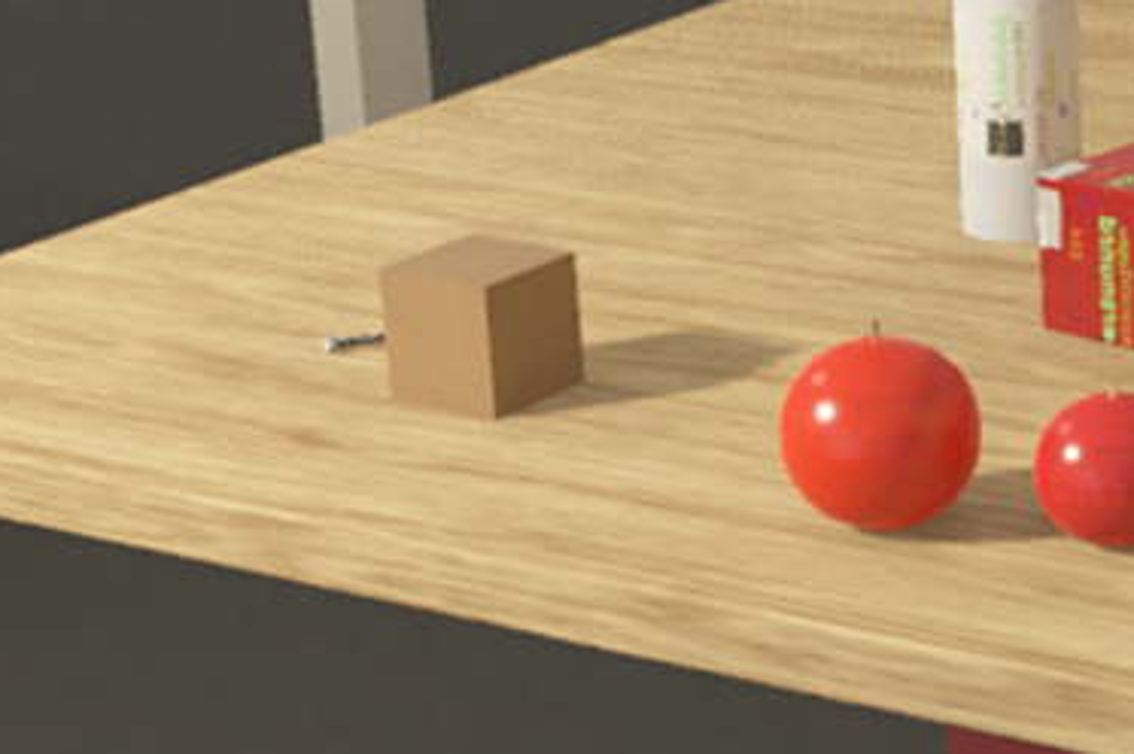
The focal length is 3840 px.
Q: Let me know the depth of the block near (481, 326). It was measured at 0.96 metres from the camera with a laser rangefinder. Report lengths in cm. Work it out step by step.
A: Depth = 96.0 cm, as given
So the depth is 96.0 cm.
